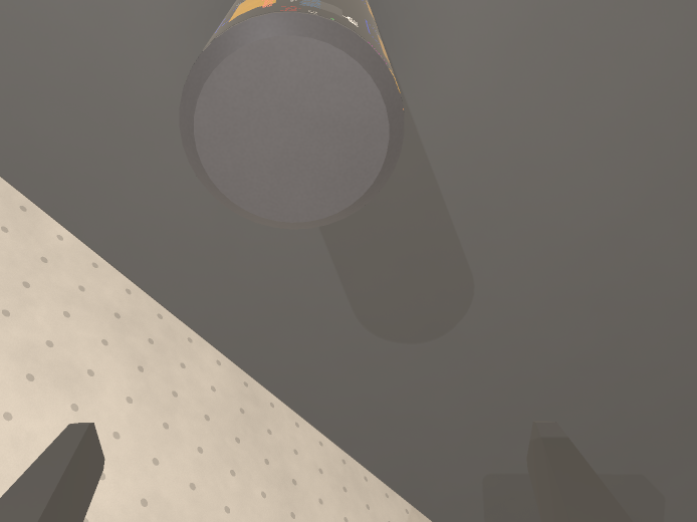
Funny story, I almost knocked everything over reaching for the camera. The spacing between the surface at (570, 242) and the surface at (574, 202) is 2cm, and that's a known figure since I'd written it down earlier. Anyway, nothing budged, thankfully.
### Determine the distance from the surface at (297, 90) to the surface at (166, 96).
Around 13.9cm.

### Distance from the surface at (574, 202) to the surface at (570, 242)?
2cm.

